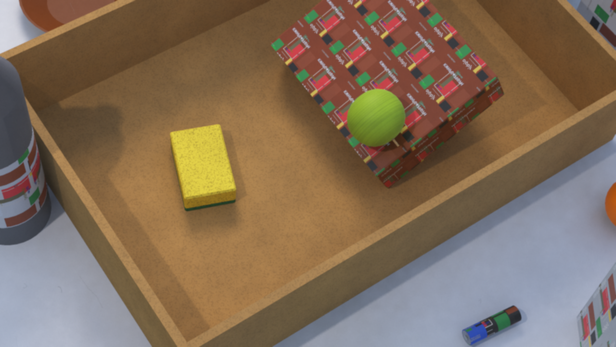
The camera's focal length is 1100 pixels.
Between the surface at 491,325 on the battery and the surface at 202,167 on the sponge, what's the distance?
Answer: About 36 cm, straight-line.
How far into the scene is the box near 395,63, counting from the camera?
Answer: Its depth is about 124.7 cm.
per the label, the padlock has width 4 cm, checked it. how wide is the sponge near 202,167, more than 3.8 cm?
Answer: yes
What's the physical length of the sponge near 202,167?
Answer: 9.4 cm or so.
